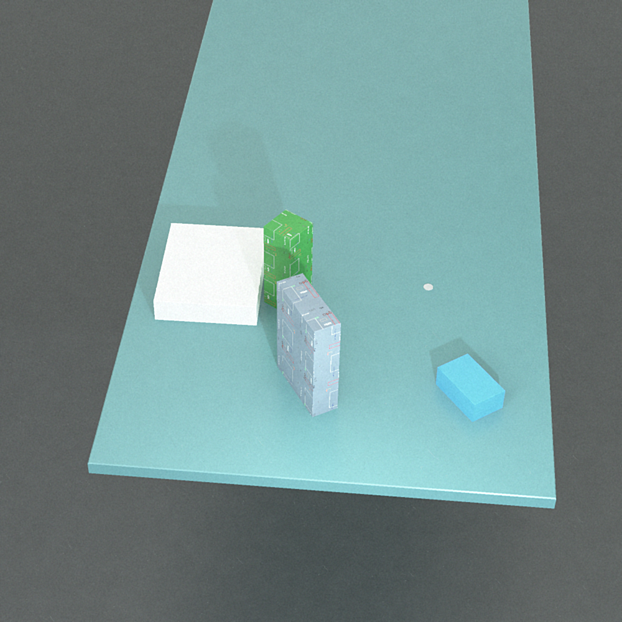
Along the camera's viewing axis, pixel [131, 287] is 4.33 m out.
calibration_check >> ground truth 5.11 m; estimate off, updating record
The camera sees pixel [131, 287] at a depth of 5.11 m.
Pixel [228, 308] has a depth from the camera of 3.35 m.
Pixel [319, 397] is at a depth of 3.13 m.
